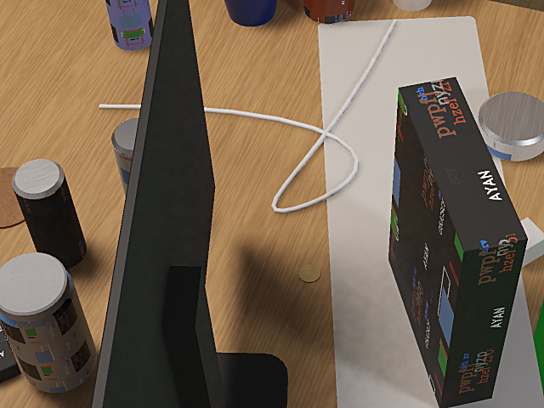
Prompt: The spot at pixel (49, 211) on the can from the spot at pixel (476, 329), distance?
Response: 0.444m

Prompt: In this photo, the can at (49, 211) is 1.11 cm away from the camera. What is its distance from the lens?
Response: 1.11 cm can't be right. It looks like about 1.11m.

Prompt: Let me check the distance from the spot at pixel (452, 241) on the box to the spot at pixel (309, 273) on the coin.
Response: 0.308m

